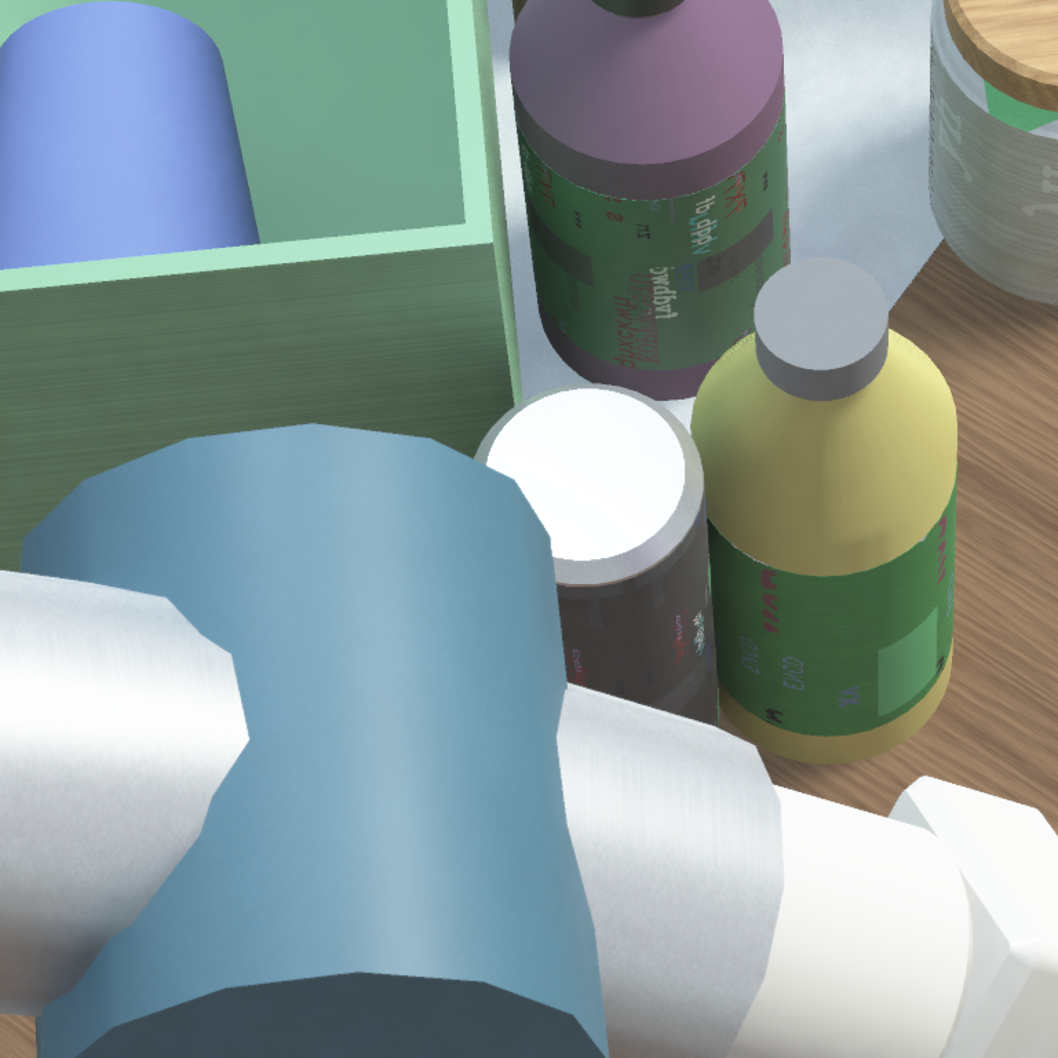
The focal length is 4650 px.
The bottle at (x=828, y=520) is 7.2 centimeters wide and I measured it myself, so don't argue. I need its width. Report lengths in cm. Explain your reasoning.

True size = 7.2 cm (from the question)
Answer: 7.2 cm
